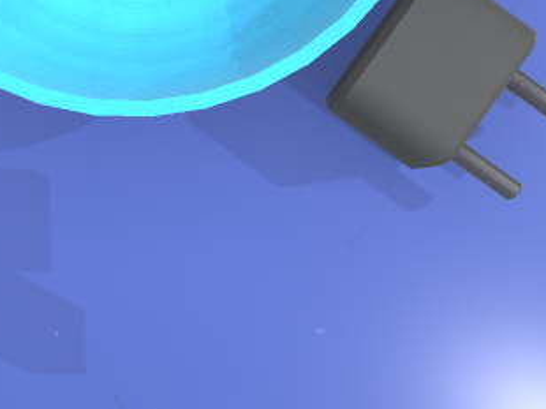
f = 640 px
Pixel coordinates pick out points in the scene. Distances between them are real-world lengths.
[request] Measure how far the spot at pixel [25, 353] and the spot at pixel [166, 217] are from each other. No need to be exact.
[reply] around 0.04 m
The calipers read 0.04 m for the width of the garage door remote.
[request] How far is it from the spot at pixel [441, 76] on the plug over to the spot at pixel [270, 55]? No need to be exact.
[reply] around 0.03 m
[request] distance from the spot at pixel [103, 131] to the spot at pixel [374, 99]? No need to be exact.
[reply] around 0.06 m
